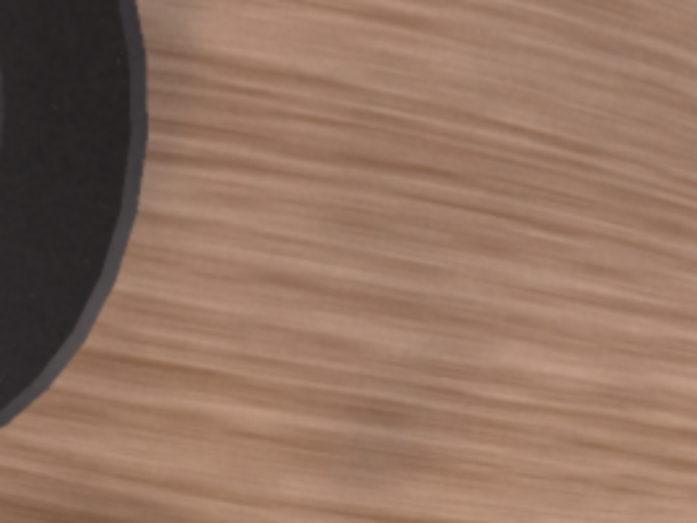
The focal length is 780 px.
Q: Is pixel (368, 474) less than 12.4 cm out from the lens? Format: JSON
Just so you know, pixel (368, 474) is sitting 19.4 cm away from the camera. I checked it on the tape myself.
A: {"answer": false}
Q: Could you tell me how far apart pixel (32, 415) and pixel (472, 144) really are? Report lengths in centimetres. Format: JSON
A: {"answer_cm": 12.6}
